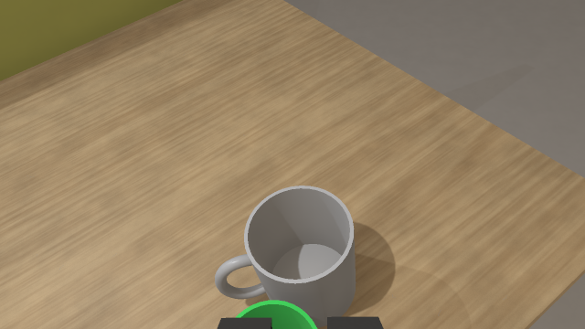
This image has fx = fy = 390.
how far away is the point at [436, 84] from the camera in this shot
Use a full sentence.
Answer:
The range from the camera to the point at [436, 84] is 145.8cm.
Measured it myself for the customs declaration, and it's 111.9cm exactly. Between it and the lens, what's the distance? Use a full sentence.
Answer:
Measured from the camera, the point at [436, 84] is 111.9cm away.
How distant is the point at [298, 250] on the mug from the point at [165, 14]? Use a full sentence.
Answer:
The straight-line distance between the point at [298, 250] on the mug and the point at [165, 14] is 47.1cm.
